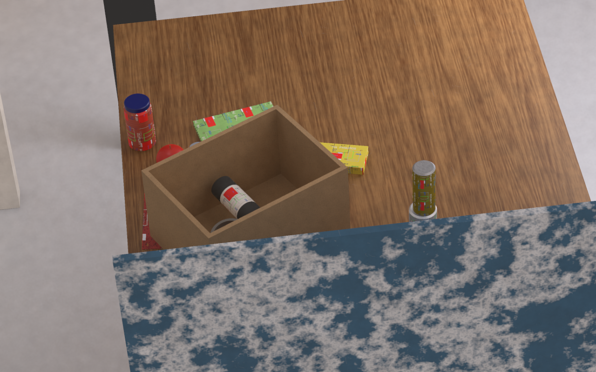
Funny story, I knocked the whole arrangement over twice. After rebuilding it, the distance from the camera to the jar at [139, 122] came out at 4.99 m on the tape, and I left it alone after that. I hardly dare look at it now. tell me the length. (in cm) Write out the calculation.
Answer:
Depth = 499.0 cm (given)
Endpoints: (135, 93), (143, 150)
Apparent size = sqrt((143 - 135)**2 + (150 - 93)**2) = 58 px
Focal length ~ 1920 px
Physical size = depth * apparent size / focal length = 499.0 * 58 / 1920 = 15.1 cm
